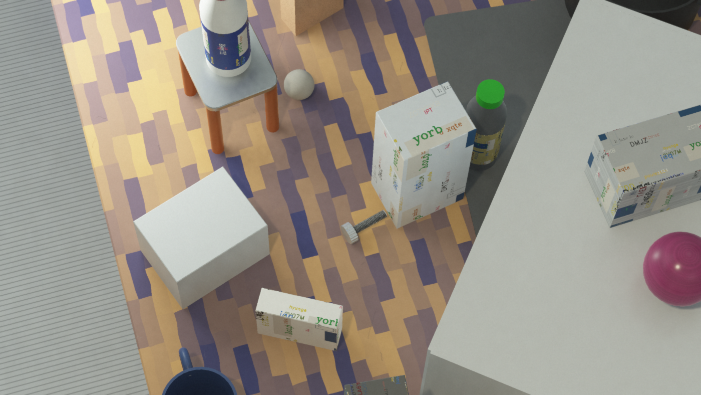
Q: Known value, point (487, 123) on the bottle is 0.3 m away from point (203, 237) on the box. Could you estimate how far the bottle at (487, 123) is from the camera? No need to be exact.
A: 1.5 m.
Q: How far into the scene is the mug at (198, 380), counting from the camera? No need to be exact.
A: 1.4 m.
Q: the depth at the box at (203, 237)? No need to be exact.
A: It's 1.5 m away.
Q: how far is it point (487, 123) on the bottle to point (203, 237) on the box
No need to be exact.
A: Straight line: 0.3 m.
